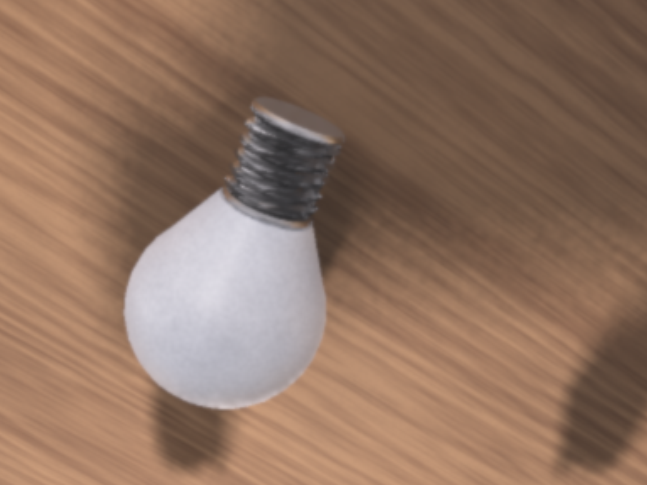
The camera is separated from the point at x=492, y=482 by 16 cm.
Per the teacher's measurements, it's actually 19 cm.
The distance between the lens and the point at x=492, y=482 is 19 cm.
